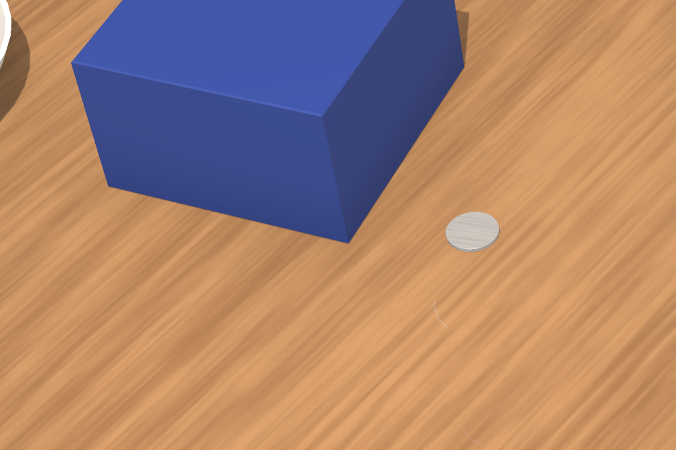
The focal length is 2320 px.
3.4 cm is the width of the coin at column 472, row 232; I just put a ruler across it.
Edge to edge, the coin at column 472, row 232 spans 3.4 cm.
